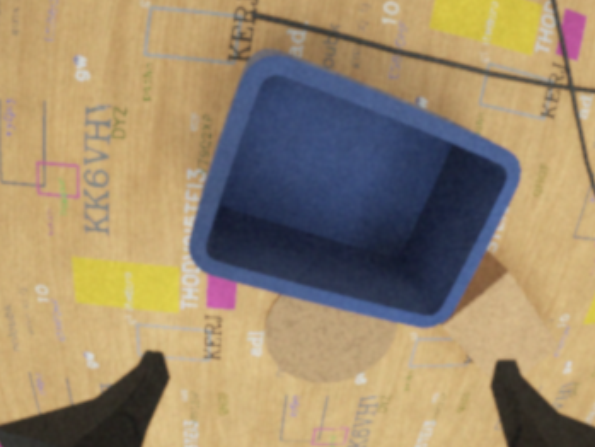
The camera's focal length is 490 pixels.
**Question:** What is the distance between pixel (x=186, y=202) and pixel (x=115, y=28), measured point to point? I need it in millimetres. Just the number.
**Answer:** 105

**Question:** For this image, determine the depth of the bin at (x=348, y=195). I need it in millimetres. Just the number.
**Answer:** 278

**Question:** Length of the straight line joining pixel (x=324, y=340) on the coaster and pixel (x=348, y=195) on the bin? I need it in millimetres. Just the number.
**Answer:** 101

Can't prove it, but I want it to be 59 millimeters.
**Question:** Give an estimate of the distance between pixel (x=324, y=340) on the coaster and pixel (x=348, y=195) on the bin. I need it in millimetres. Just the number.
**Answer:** 101

